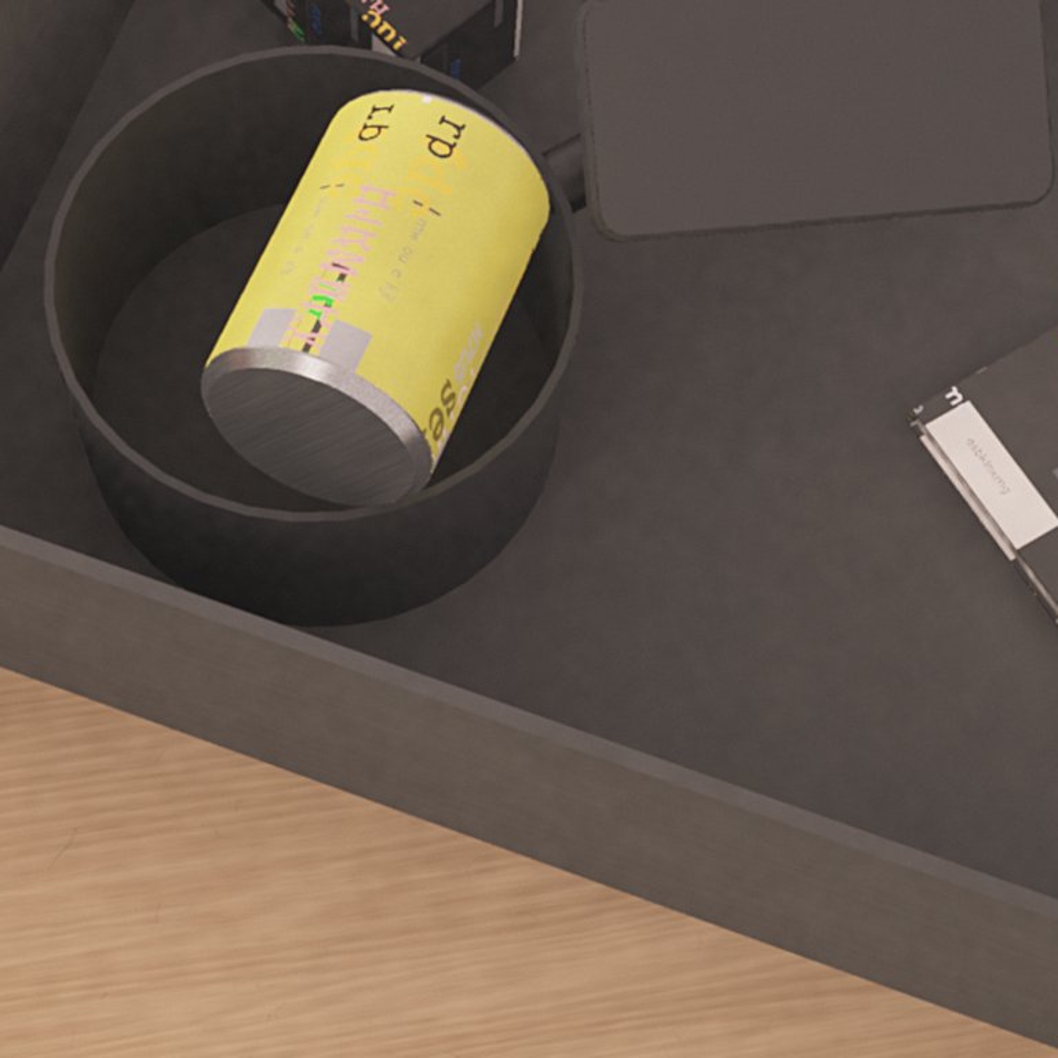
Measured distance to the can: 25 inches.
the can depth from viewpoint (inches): 25
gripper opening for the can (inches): 2.3
